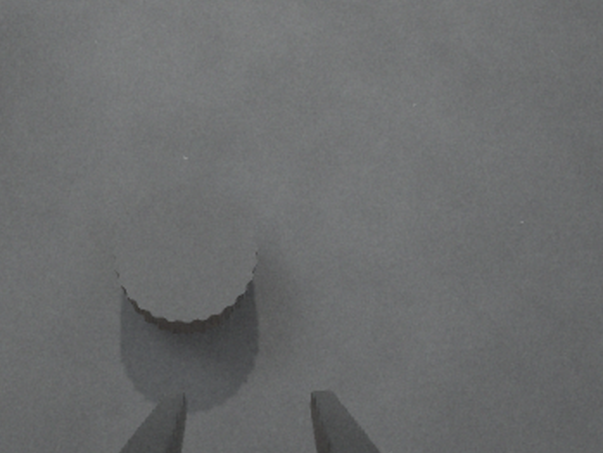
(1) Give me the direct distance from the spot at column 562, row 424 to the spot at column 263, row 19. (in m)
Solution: About 0.223 meters.
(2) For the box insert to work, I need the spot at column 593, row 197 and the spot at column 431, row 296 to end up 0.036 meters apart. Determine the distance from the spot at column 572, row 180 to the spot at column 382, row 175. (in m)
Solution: About 0.093 meters.
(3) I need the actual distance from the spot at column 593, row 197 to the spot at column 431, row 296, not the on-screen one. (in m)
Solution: About 0.097 meters.
